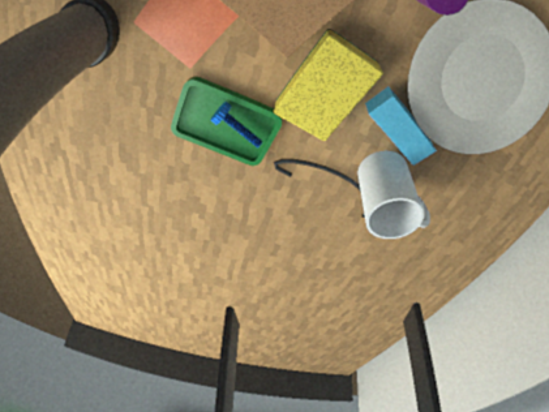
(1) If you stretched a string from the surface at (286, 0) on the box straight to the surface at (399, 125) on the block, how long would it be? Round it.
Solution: around 19 cm
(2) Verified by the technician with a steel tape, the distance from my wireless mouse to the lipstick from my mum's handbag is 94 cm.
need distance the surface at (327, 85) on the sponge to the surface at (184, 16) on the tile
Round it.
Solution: around 17 cm
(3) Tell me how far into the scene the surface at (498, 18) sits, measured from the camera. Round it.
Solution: around 26 cm
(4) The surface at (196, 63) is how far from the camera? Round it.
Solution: around 35 cm
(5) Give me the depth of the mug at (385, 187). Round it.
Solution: around 36 cm
